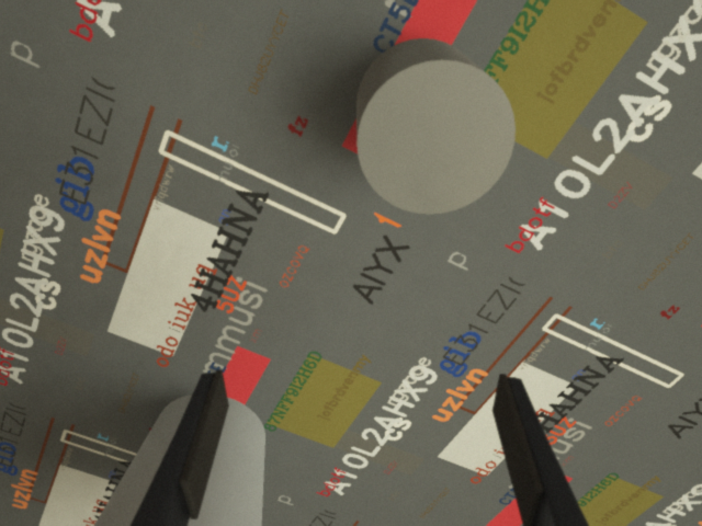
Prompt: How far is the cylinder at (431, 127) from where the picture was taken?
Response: 5.4 inches

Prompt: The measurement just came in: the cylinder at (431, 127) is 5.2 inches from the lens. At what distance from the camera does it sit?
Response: 5.2 inches

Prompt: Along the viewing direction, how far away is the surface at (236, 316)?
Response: 8.3 inches

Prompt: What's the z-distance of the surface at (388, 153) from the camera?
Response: 5.3 inches

